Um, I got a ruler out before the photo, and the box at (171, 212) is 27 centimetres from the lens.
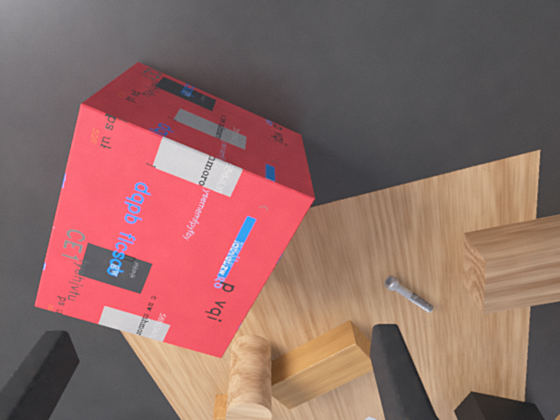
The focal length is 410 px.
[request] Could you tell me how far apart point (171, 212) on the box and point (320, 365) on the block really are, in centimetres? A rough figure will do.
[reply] 31 centimetres
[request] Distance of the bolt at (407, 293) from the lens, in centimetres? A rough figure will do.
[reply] 46 centimetres
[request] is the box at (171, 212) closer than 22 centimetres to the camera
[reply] No
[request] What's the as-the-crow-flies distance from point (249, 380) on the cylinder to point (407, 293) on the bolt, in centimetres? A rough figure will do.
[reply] 20 centimetres
